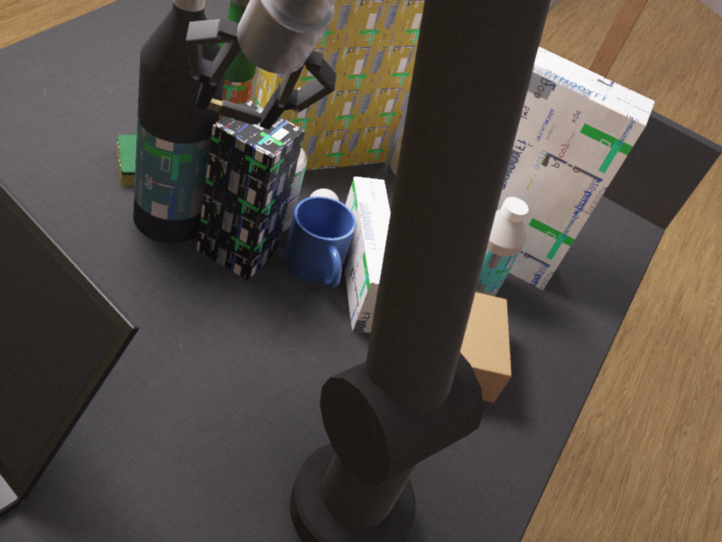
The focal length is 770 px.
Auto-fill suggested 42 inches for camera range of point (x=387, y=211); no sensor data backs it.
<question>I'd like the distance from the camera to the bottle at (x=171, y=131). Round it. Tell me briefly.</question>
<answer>About 32 inches from the camera.</answer>
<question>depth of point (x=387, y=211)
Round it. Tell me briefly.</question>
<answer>Approximately 37 inches.</answer>
